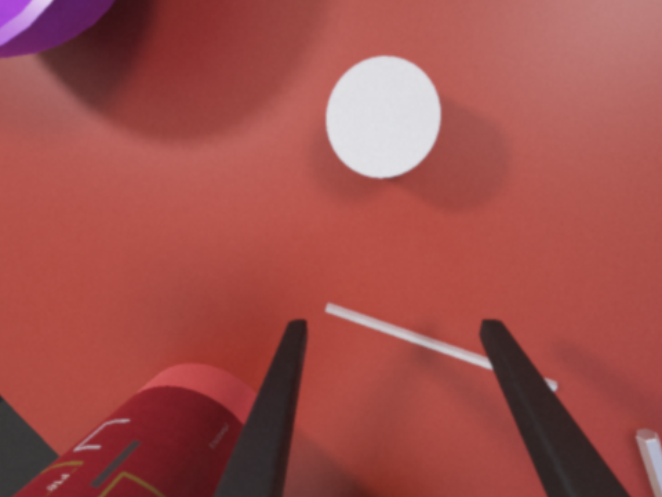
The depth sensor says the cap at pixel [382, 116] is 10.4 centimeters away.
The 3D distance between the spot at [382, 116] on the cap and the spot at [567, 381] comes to 12.2 centimeters.
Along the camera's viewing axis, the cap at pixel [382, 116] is 10.4 centimeters out.
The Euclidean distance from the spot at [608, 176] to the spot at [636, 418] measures 9.5 centimeters.
